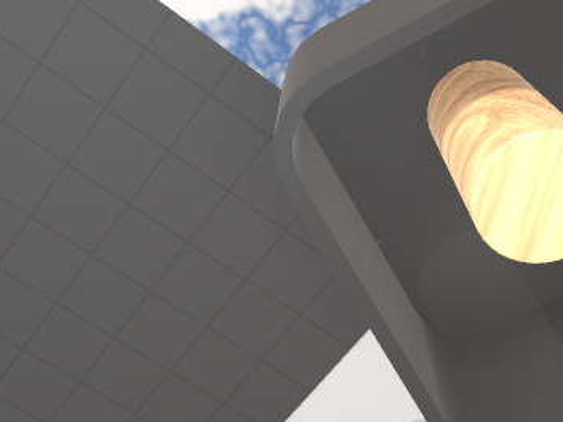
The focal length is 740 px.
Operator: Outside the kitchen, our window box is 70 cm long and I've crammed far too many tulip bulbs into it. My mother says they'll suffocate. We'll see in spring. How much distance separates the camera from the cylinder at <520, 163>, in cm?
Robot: 19.7 cm
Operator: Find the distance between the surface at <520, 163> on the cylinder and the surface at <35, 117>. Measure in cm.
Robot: 18.9 cm
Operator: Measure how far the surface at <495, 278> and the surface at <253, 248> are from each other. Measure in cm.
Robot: 10.3 cm
